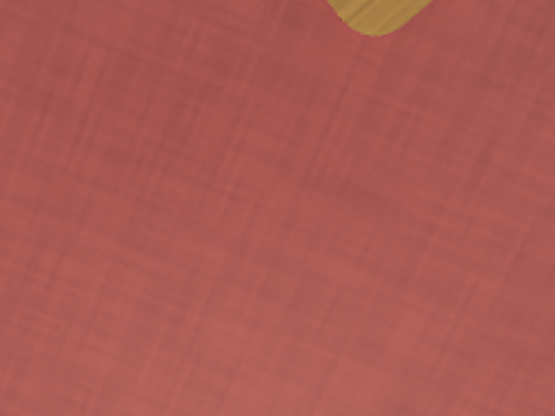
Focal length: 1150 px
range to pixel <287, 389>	8.2 inches.
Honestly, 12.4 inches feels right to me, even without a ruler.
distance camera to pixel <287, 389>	8.2 inches.
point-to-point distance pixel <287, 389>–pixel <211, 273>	1 inch.
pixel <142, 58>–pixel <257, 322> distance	2 inches.
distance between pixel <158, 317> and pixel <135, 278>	0.3 inches.
